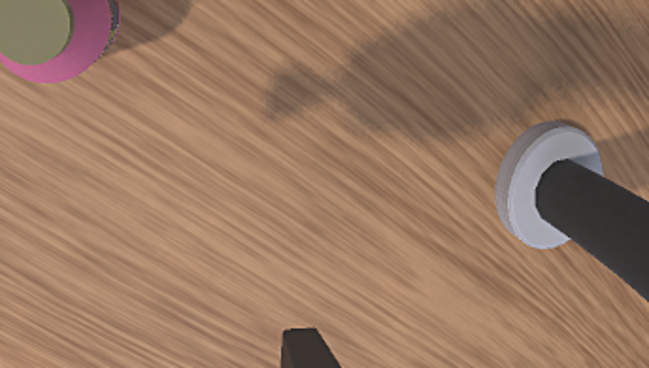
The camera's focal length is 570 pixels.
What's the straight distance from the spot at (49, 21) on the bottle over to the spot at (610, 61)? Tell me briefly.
About 0.38 m, straight-line.
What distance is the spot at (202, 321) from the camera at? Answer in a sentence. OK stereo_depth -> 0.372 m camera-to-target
The answer is 0.372 m.
